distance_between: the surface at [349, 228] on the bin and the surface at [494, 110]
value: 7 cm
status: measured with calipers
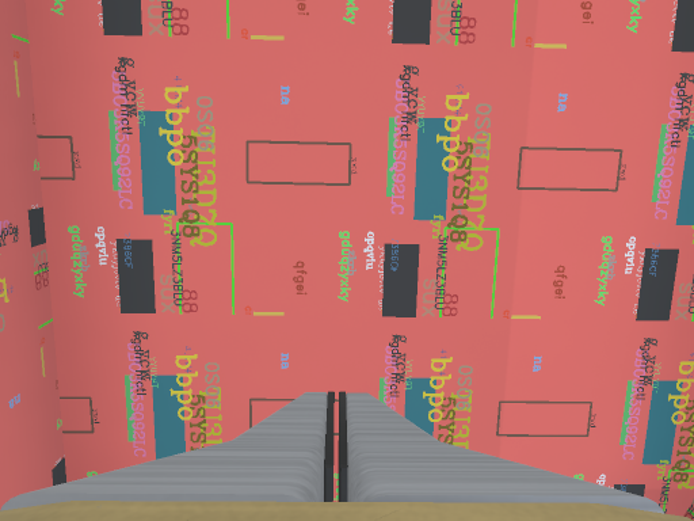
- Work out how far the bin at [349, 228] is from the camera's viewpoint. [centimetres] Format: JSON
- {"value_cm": 21}
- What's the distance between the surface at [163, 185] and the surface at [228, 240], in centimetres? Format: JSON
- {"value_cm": 3}
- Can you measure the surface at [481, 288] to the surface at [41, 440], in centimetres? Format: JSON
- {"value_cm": 18}
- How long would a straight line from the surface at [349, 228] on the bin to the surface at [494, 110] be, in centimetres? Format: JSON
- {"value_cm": 7}
